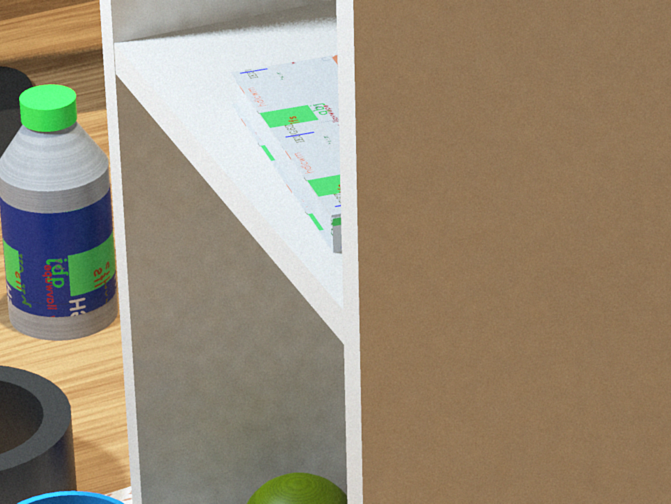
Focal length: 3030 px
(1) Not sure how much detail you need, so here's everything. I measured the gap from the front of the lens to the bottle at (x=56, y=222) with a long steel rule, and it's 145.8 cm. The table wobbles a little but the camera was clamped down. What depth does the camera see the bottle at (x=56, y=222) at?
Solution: 145.8 cm.
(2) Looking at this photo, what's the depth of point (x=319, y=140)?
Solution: 108 cm.
